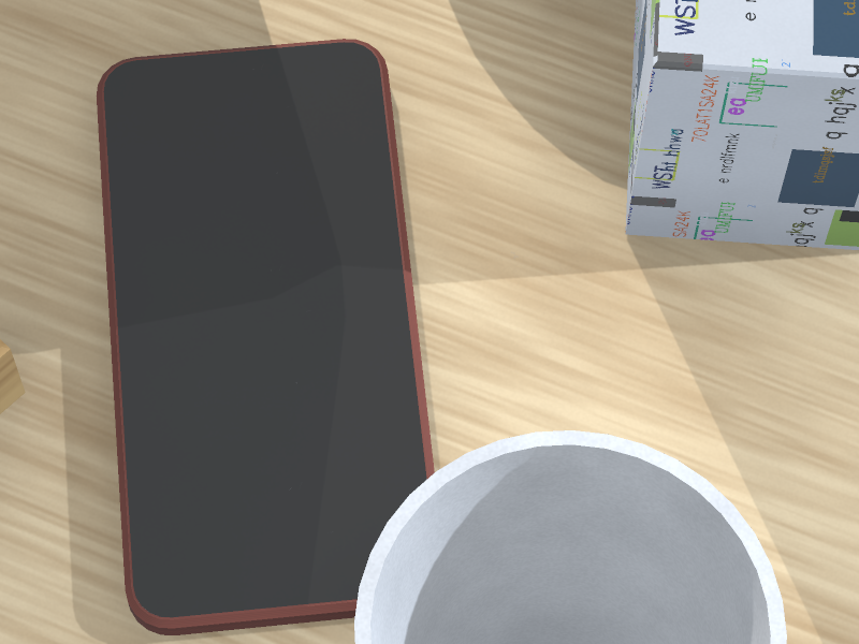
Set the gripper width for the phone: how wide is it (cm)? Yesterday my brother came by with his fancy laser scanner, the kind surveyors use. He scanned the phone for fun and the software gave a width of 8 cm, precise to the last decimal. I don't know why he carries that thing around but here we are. 8 cm
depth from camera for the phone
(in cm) 66 cm
